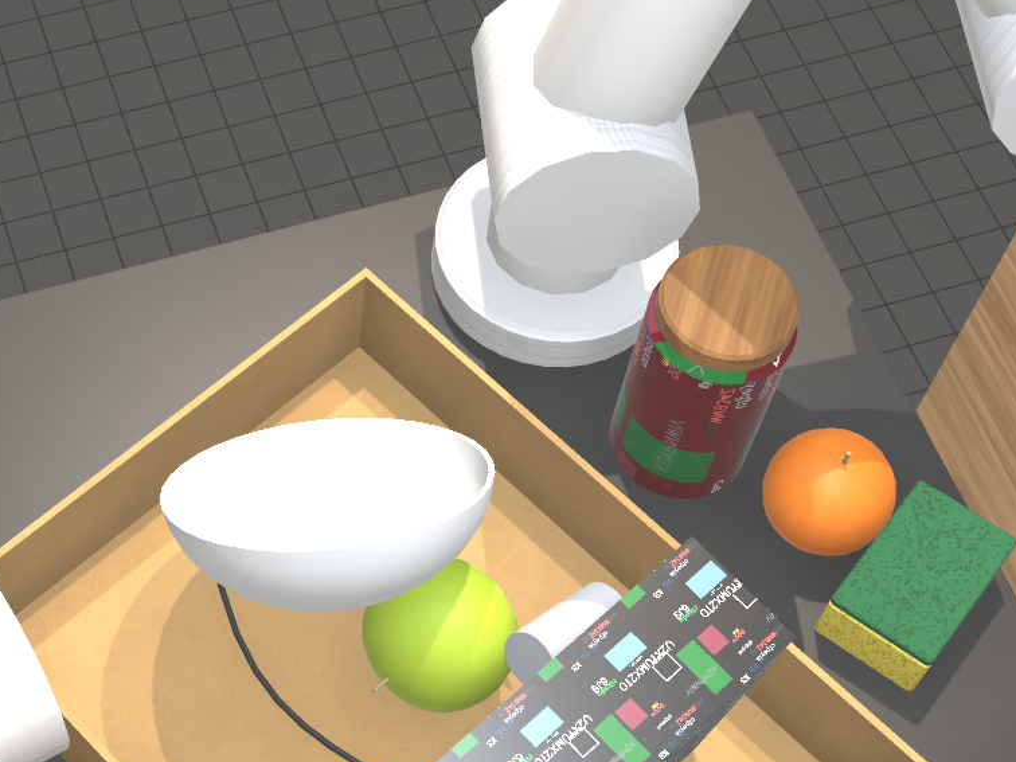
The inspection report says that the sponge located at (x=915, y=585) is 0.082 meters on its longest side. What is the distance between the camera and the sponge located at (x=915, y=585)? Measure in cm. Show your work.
Physical size ≈ 8.2 cm, as given
Edge pixels: (861, 659), (968, 508)
Size in pixels = √((968 - 861)² + (659 - 508)²) = 185 px
Focal length ≈ 2060 px
Distance from the camera = focal length · physical size / size in pixels = 2060 · 8.2 / 185 = 91.3 cm
